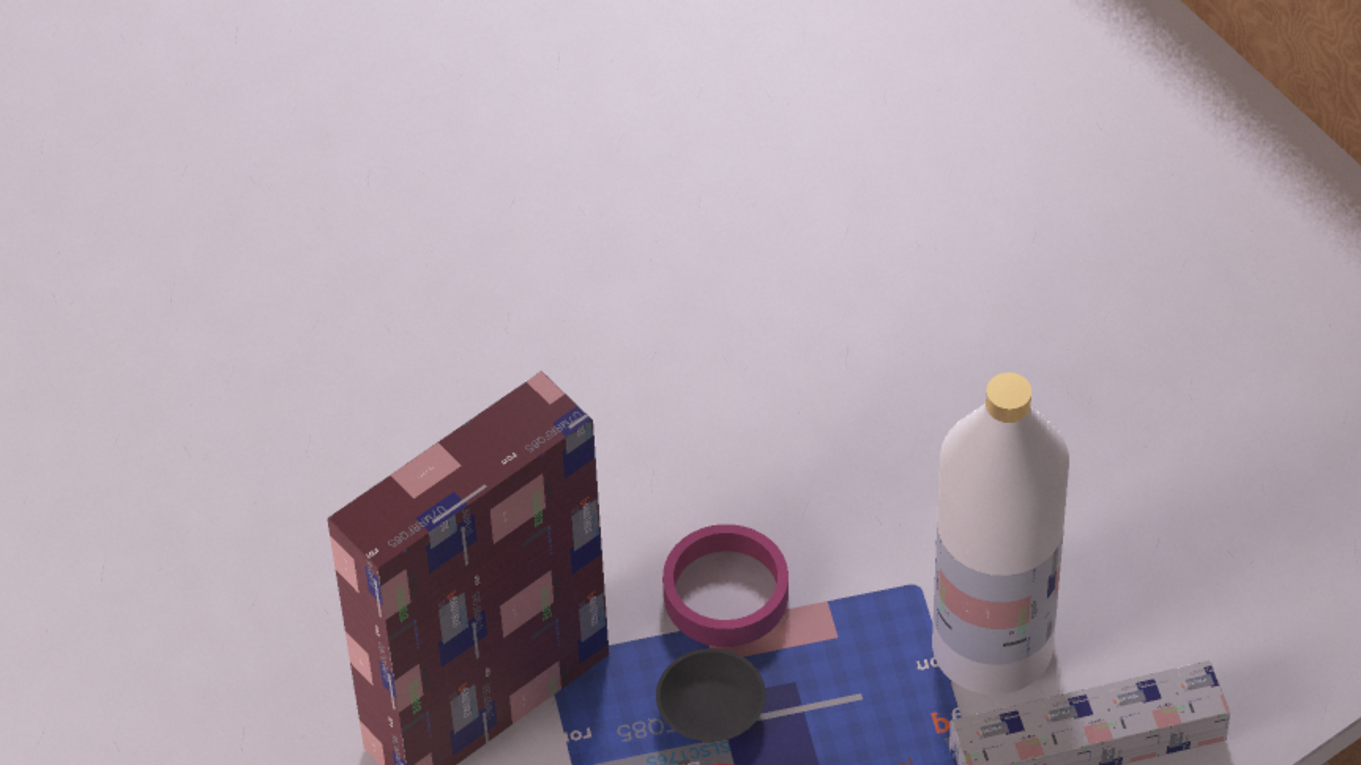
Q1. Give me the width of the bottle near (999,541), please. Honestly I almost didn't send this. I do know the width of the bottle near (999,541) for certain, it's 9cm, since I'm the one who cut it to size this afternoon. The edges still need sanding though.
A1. 9cm

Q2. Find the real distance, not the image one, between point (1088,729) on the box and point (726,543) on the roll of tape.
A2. around 33cm

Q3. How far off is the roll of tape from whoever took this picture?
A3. around 344cm

